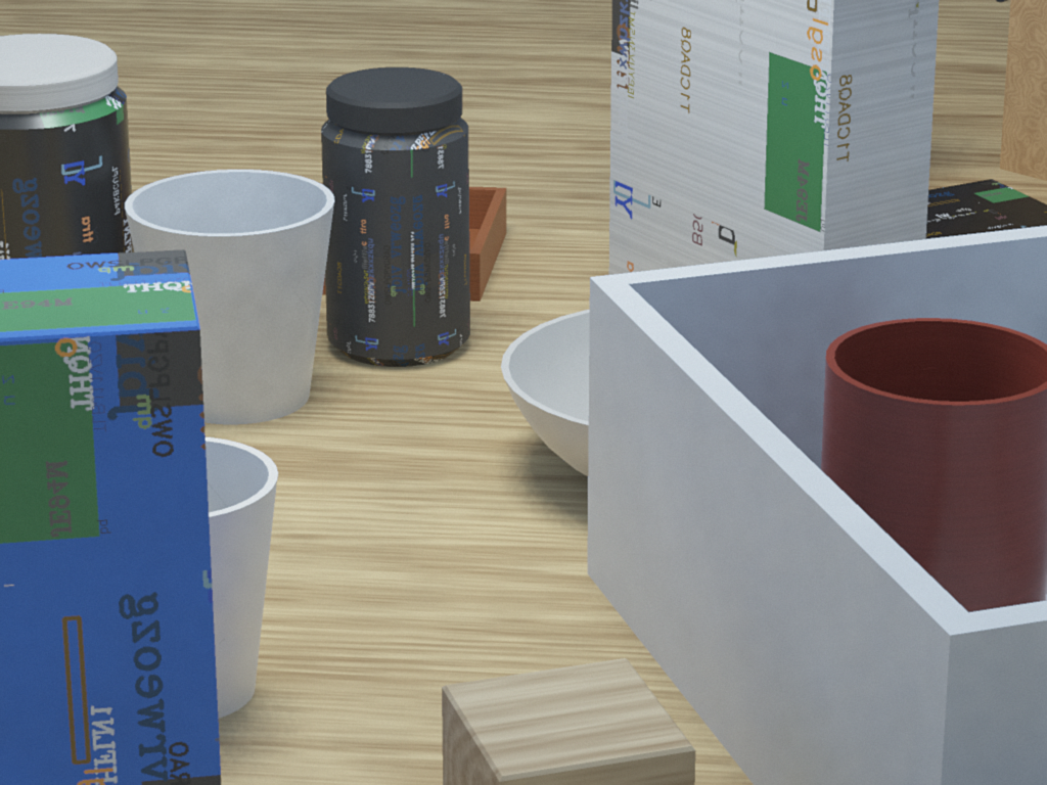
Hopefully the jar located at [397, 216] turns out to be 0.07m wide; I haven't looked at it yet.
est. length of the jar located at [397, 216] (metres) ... 0.13
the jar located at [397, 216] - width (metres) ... 0.06
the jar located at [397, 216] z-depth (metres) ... 1.26
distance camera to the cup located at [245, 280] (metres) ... 1.2
